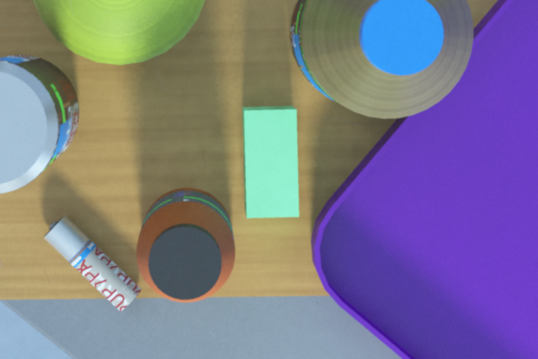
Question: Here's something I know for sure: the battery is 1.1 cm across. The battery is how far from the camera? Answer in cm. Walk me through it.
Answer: Physical size = 1.1 cm (from the question)
Edges: (81, 273), (102, 251)
Size in pixels = √((102 − 81)² + (273 − 251)²) = 30 px
Focal length ≈ 1830 px
Depth = focal length × physical size ÷ size in pixels = 1830 × 1.1 ÷ 30 = 67.1 cm
